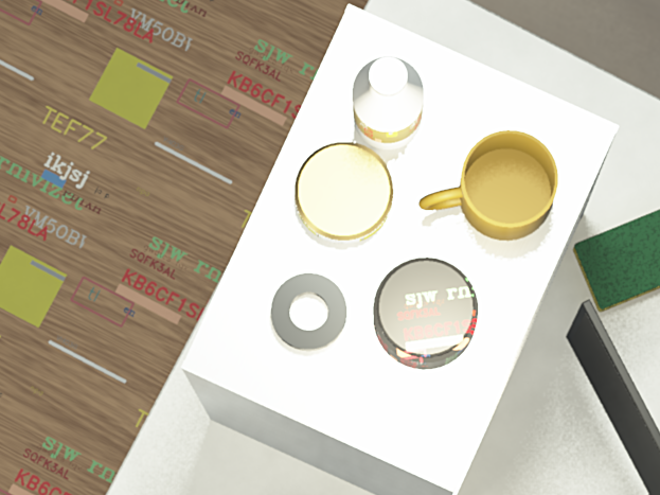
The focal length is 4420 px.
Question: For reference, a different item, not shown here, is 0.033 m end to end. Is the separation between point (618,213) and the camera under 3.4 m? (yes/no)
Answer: No

